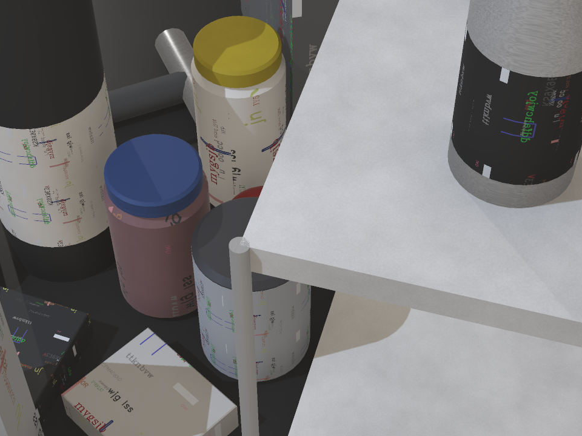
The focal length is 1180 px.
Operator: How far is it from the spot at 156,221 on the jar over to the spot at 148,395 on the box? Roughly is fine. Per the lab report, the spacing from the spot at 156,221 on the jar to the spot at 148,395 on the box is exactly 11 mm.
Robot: That 11 mm doesn't fit this picture. I'd estimate 11 cm.
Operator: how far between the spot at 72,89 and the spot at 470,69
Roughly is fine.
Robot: 32 cm
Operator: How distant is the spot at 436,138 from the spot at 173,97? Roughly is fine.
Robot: 44 cm
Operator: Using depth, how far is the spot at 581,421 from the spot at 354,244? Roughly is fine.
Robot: 32 cm
